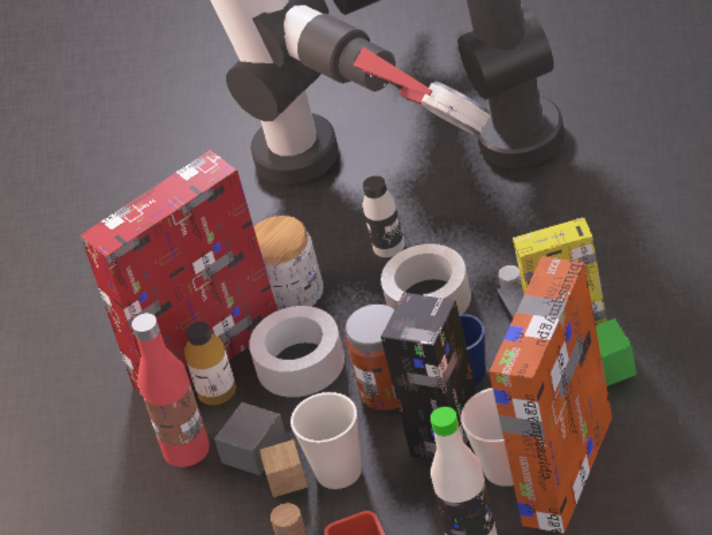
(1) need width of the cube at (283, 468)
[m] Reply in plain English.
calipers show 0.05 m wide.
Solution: 0.05 m wide.
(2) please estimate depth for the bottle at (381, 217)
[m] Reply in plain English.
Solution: The depth is 4.62 m.
